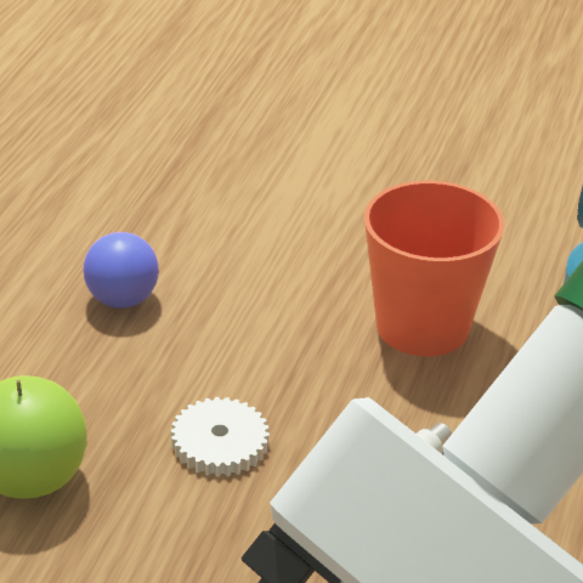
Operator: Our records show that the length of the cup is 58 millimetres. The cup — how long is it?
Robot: 58 millimetres
